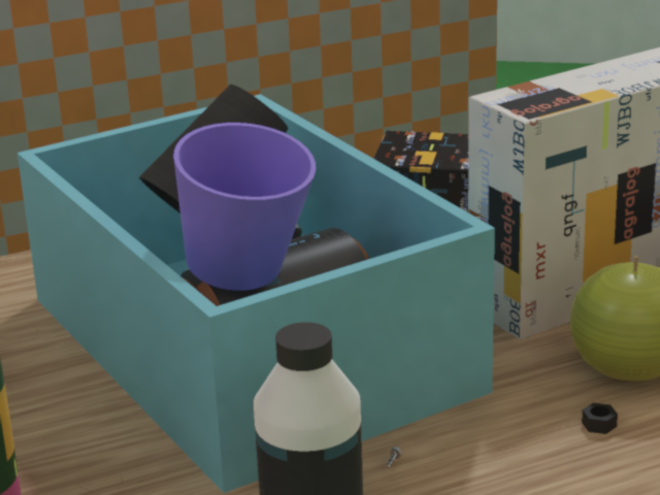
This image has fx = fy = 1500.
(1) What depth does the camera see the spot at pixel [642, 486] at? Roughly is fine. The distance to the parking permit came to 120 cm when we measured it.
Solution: 89 cm
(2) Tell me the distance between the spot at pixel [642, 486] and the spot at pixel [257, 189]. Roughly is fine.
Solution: 31 cm
